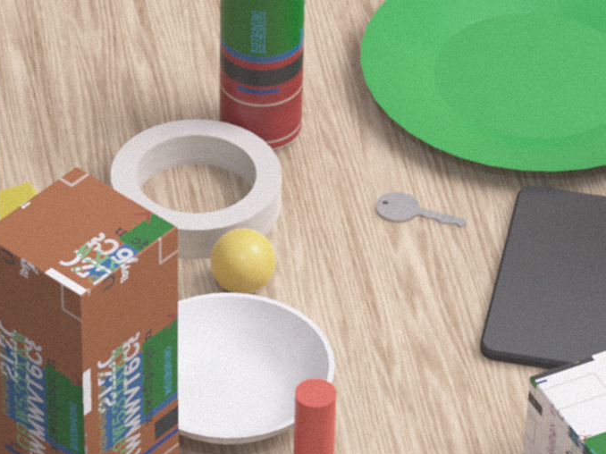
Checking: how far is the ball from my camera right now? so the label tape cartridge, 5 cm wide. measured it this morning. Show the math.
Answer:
True size ≈ 3.9 cm
Endpoints: (210, 261), (274, 261)
Size in the image = 274 - 210 = 64 px
Focal length ≈ 3640 px
Depth = focal length · true size / size in the image = 3640 · 3.9 / 64 = 221.8 cm
